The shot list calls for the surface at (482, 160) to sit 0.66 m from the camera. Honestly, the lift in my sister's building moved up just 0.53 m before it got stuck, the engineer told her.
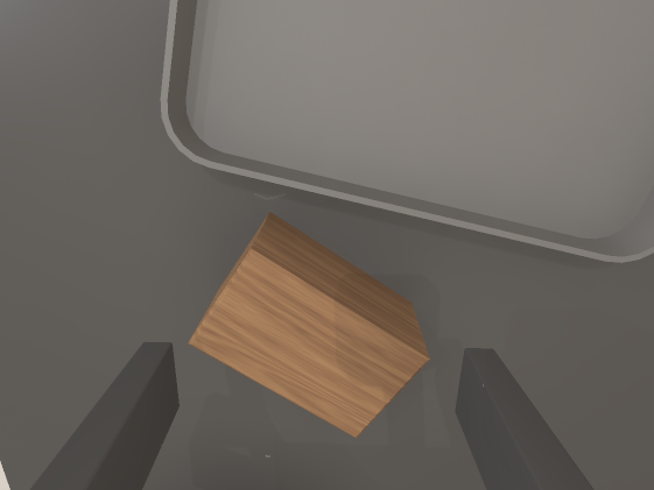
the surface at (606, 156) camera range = 0.147 m.
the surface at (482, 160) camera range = 0.148 m.
